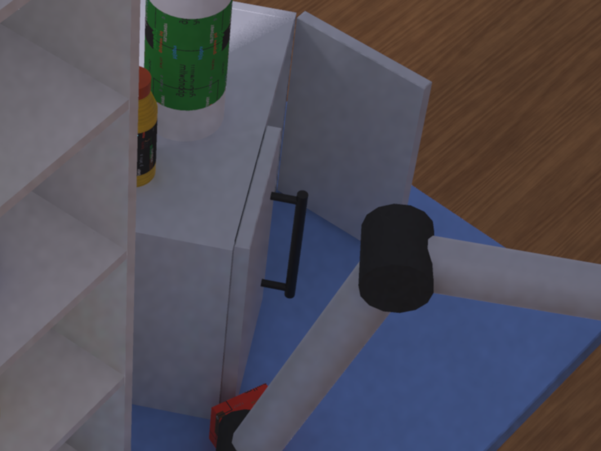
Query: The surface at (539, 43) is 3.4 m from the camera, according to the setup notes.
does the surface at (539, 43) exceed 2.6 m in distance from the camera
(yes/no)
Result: Yes
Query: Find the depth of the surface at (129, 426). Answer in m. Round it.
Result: Roughly 1.5 m
